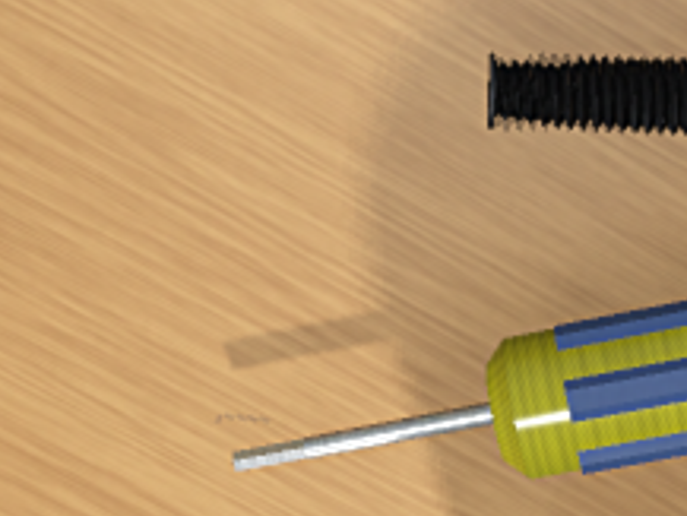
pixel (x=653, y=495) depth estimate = 0.19m
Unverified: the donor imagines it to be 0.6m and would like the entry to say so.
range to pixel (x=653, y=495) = 0.19m
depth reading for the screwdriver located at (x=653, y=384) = 0.17m
